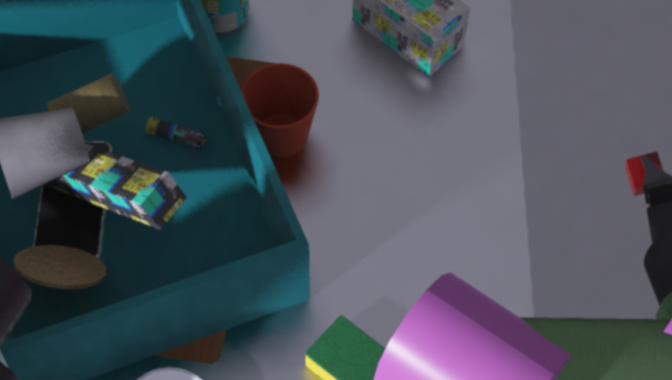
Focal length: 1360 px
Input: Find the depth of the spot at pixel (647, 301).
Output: 7.7 feet
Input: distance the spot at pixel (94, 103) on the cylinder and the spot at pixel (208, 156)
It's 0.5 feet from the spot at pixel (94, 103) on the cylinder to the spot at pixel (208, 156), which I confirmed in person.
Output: 0.5 feet
